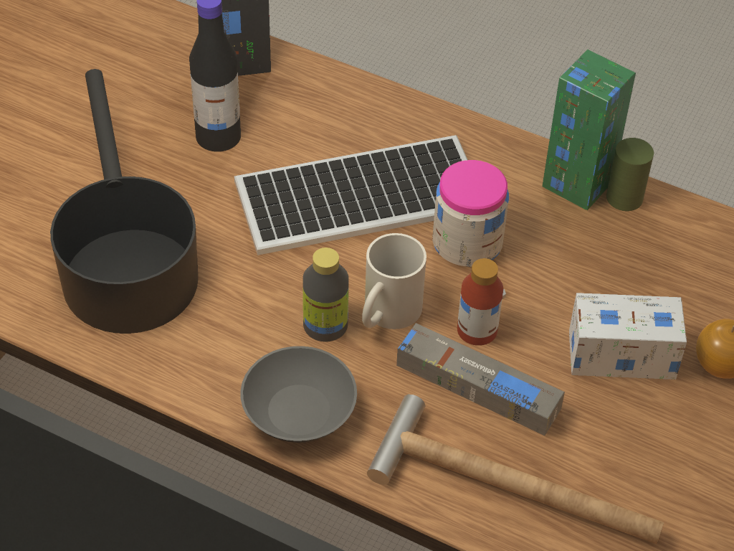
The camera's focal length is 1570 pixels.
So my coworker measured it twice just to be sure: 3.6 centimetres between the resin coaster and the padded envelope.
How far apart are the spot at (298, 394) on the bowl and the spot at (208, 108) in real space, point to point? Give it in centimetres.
42 centimetres
